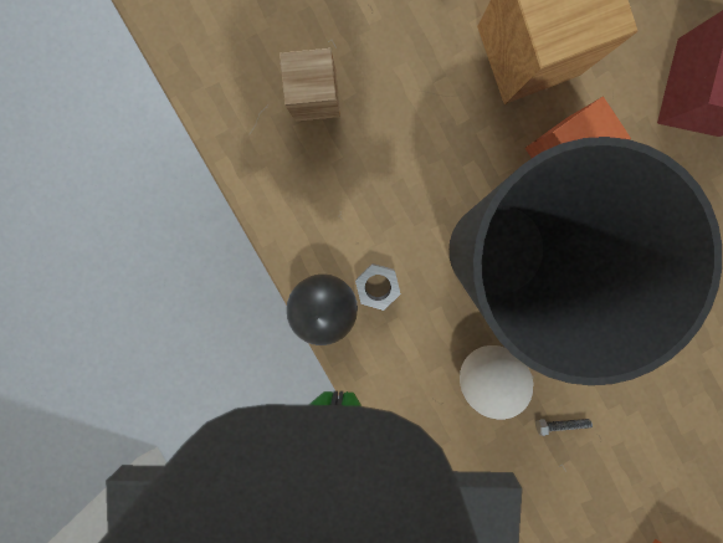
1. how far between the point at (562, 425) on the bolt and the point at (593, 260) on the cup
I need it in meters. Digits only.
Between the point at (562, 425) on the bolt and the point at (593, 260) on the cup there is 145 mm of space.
0.145
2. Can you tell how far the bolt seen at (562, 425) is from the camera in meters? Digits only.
0.287
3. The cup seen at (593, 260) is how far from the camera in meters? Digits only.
0.223
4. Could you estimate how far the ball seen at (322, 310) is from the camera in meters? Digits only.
0.24
